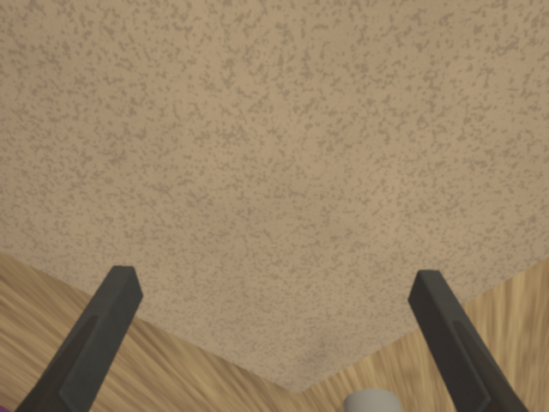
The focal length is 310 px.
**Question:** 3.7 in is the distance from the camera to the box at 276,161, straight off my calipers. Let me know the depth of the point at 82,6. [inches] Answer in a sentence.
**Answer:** The range from the camera to the point at 82,6 is 2.9 in.

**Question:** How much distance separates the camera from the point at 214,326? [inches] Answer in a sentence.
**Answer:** Relative to the camera, the point at 214,326 sits at a depth of 5.5 in.

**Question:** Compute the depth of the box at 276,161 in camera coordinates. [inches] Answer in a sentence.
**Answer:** The camera is separated from the box at 276,161 by 3.7 in.

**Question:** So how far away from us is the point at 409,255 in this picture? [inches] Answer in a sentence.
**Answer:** The point at 409,255 sits 4.4 in from the camera.

